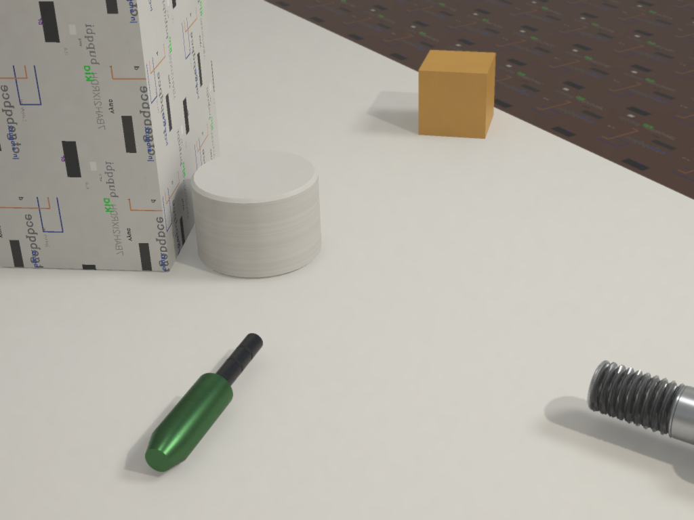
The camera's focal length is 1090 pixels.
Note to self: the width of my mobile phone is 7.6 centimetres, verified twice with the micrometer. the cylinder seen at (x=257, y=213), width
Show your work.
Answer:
Distance from the camera ≈ 41.1 cm
Edges: (195, 218), (319, 210)
Size in the image = sqrt((319 - 195)^2 + (218 - 210)^2) = 124 px
Real size = distance from the camera * size in the image / focal length = 41.1 * 124 / 1090 = 4.7 cm
